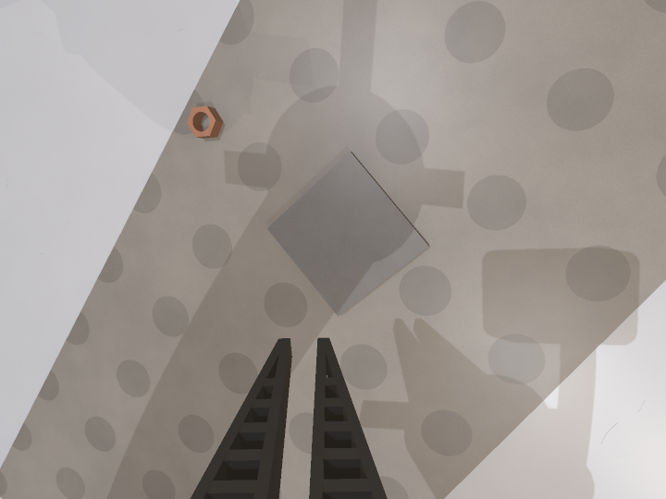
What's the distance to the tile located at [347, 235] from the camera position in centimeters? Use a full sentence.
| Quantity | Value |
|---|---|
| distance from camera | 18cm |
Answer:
Along the camera's viewing axis, the tile located at [347, 235] is 18cm out.
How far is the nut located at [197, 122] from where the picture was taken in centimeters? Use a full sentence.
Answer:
The depth of the nut located at [197, 122] is 19.1cm.
